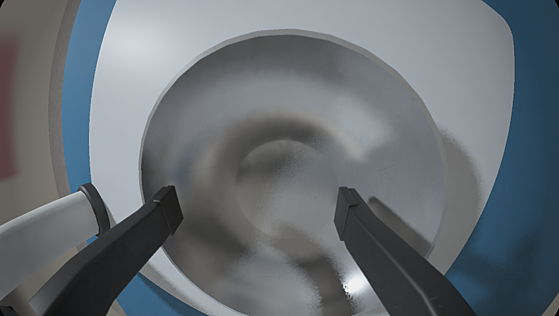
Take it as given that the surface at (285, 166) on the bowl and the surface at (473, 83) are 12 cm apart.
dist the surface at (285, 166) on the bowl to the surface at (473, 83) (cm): 12
